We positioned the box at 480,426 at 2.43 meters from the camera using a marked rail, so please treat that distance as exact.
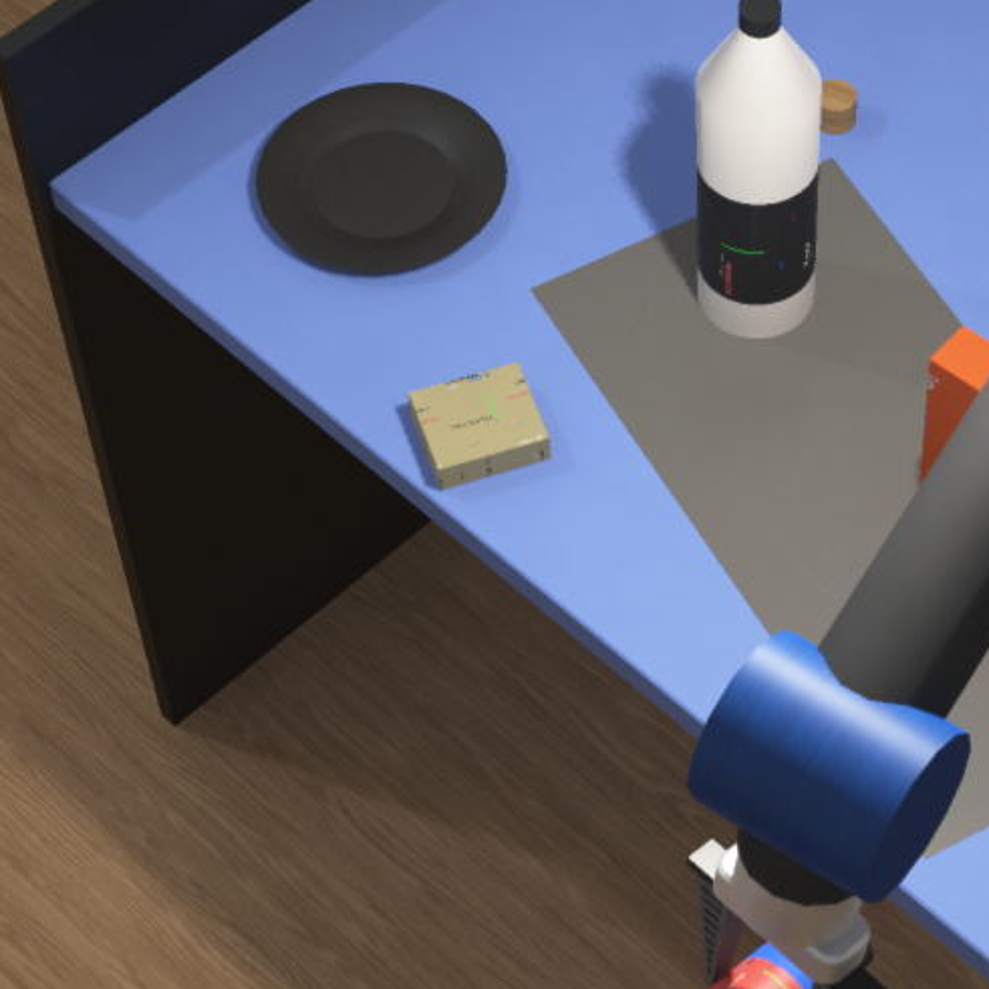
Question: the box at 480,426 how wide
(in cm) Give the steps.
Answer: Distance = 243.0 cm (given)
Edge pixels: (421, 442), (537, 409)
Apparent size = √((537 - 421)² + (442 - 409)²) = 121 px
Focal length ≈ 3360 px
Real size = distance × apparent size / focal length = 243.0 × 121 / 3360 = 8.8 cm
